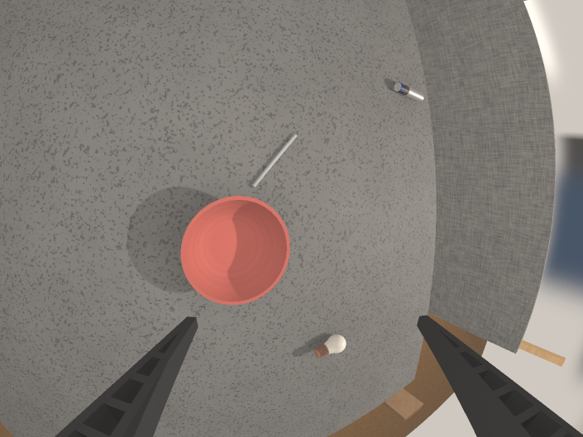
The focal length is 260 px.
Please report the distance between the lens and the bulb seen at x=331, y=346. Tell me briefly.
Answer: Roughly 27.6 cm.
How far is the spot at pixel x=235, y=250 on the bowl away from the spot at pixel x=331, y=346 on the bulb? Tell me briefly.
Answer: Close to 16.7 cm.
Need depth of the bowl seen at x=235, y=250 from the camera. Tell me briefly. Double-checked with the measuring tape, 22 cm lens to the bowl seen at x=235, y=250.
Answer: I'll go with the given 22 cm.
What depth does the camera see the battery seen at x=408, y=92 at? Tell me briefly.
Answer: 27.7 cm.
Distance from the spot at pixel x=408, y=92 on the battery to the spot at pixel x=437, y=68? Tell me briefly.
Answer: It comes to 36.1 cm.
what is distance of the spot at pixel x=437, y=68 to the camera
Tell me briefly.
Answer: Depth: 48.2 cm.
